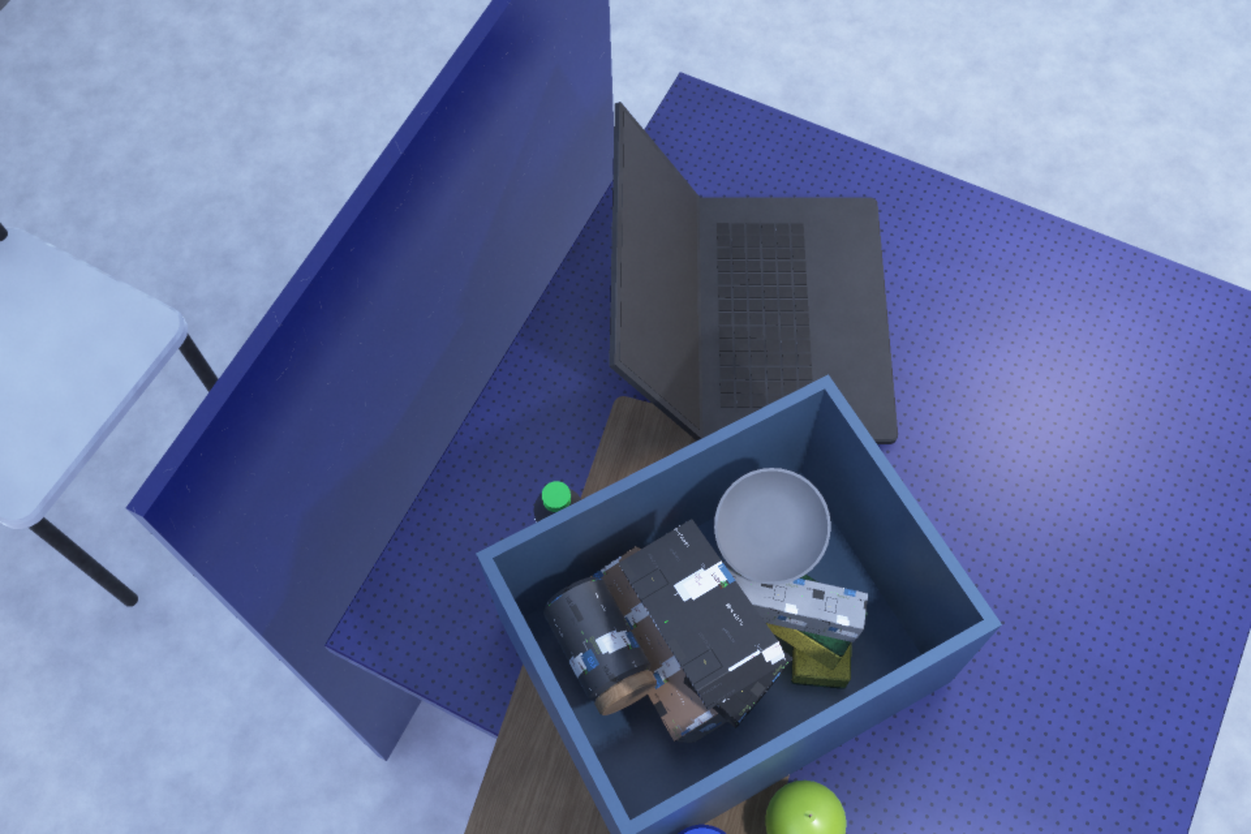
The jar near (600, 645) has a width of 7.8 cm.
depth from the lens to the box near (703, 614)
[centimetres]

134.3 cm

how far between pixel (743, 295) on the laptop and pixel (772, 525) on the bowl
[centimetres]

42.9 cm

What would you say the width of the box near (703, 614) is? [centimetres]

9.8 cm

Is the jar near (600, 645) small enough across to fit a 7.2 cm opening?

no

